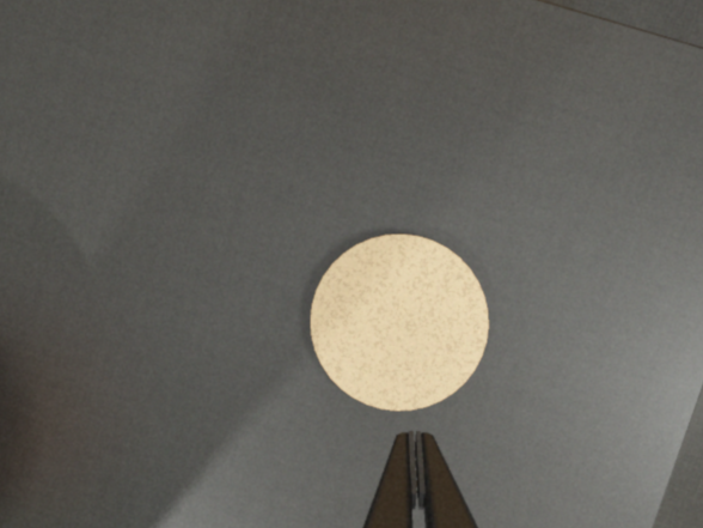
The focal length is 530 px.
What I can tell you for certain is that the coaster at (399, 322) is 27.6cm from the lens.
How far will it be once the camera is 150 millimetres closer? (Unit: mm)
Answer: 126
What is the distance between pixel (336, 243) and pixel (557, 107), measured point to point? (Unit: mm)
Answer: 134
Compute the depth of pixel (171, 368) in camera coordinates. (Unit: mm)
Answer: 293
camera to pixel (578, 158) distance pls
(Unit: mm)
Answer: 266
